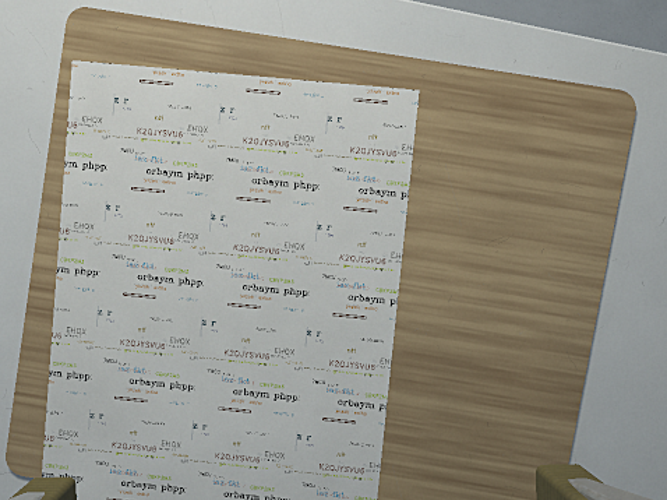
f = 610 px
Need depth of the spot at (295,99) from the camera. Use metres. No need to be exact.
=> 0.37 m
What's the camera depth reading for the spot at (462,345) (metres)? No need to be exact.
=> 0.37 m
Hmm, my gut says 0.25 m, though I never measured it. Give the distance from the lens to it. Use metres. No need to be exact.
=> 0.37 m
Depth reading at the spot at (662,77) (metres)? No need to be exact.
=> 0.38 m
